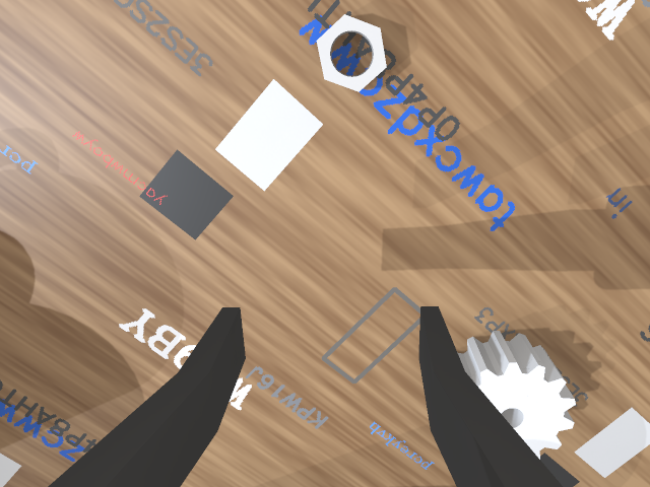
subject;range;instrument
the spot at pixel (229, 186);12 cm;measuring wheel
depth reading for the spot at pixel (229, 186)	12 cm.
